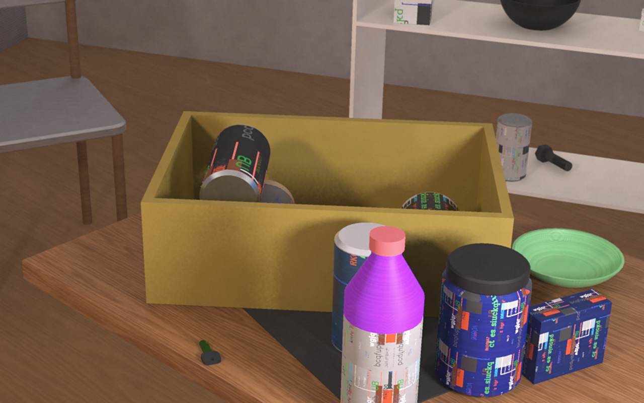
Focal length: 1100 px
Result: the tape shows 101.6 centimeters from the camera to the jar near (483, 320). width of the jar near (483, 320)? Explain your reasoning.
Distance = 101.6 cm (your figure)
Endpoints: (439, 315), (527, 325)
Size in the image = √((527 - 439)² + (325 - 315)²) = 89 px
True size = distance × size in the image / focal length = 101.6 × 89 / 1100 = 8.2 cm
